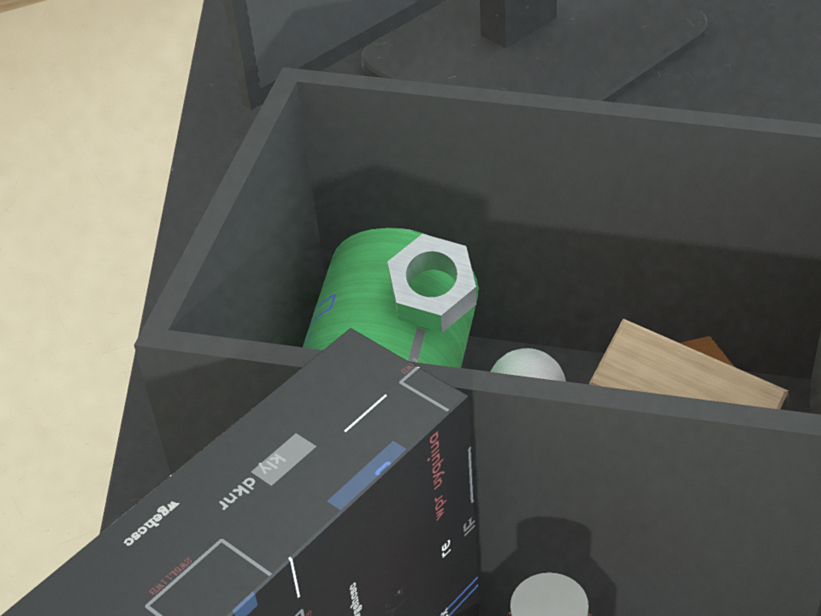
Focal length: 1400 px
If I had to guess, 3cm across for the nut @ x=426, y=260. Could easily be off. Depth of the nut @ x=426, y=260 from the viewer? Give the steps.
True span: about 3.9 cm
Endpoints: (392, 291), (472, 274)
Span in the image = sqrt((472 - 392)^2 + (291 - 274)^2) = 82 px
Distance = focal length * true span / span in the image = 1400 * 3.9 / 82 = 66.6 cm
